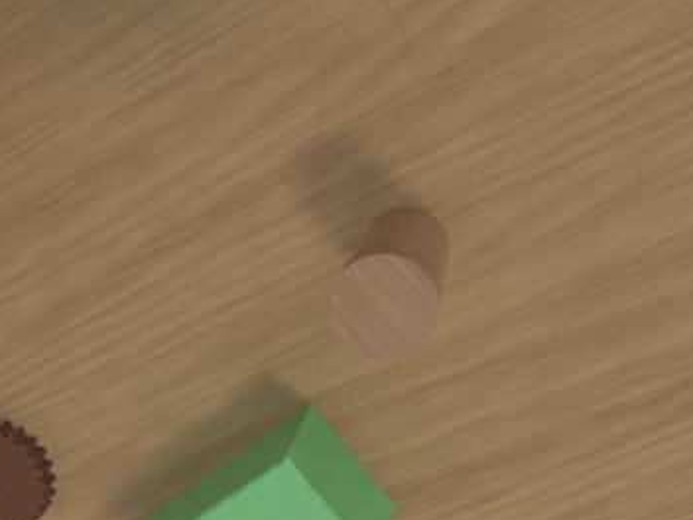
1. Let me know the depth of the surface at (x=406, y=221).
29.3 cm.
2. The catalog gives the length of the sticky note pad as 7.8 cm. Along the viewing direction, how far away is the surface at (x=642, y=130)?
29.8 cm.
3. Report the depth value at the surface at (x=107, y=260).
33.9 cm.
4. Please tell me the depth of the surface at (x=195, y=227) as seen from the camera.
33 cm.
